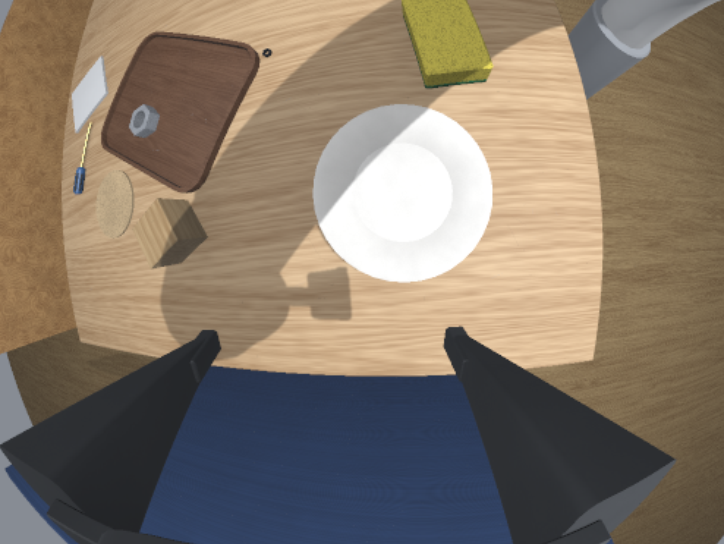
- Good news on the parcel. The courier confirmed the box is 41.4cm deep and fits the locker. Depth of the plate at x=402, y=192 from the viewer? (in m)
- 0.287m or so.
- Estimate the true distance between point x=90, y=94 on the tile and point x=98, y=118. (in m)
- About 0.068m apart.
